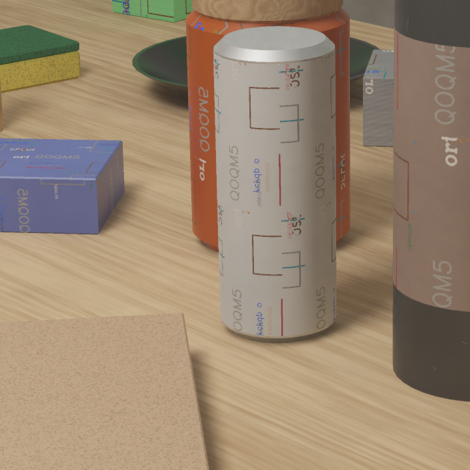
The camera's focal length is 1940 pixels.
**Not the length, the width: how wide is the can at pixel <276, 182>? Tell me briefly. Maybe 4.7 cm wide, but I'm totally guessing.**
That'd be about 5.2 cm.

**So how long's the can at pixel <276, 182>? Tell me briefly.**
It's about 14 cm long.

